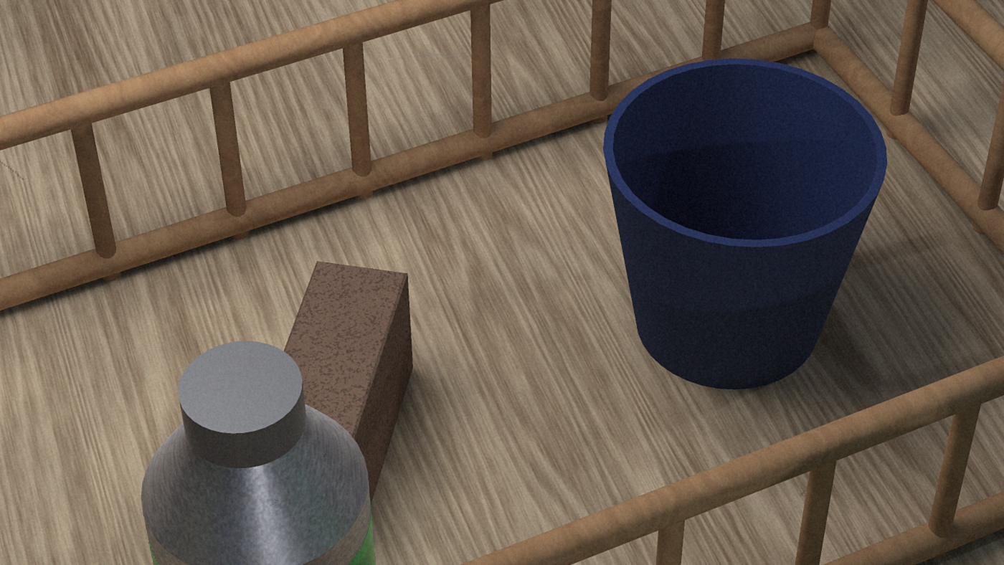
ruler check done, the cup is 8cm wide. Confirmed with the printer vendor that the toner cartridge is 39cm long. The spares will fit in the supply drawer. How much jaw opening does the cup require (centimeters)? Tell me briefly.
The answer is 8cm.
